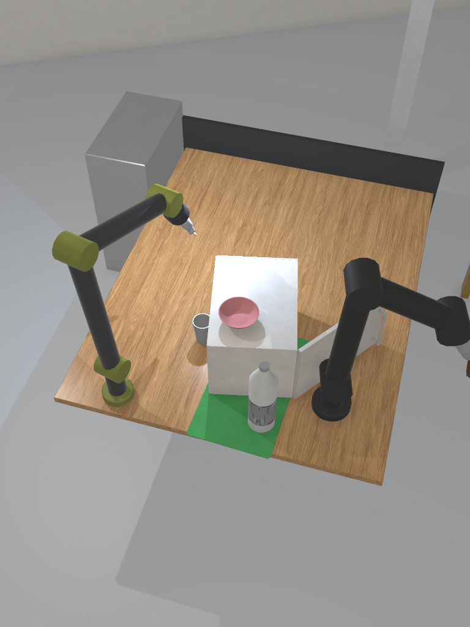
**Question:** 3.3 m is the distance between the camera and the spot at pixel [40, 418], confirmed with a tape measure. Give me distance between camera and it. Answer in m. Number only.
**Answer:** 3.3

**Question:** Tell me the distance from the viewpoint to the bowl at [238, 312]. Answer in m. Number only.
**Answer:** 2.45

